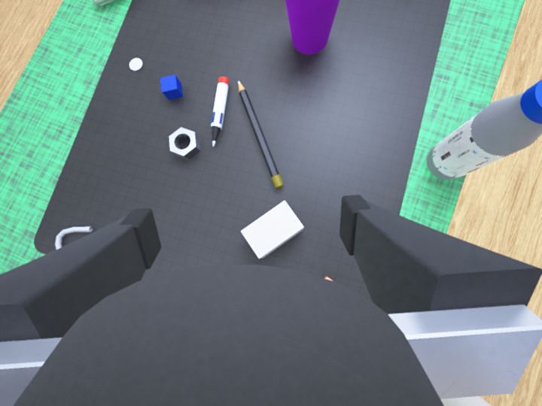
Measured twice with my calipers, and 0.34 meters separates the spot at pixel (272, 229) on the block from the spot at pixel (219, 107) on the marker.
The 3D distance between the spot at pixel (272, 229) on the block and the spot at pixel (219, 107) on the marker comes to 0.34 meters.
